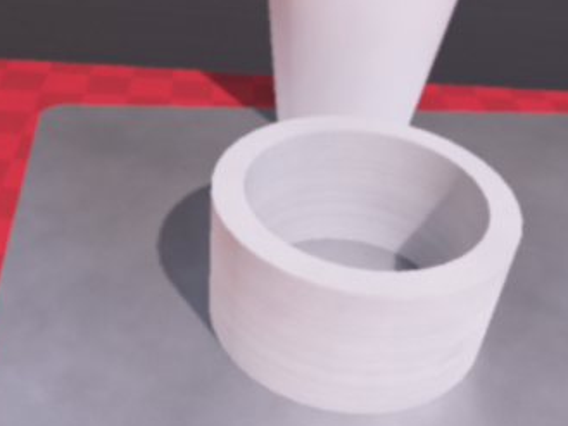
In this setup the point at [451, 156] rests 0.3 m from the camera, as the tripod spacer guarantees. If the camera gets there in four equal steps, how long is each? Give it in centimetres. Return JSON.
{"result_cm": 7.5}

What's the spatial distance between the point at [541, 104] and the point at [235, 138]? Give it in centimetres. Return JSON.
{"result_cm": 22.2}

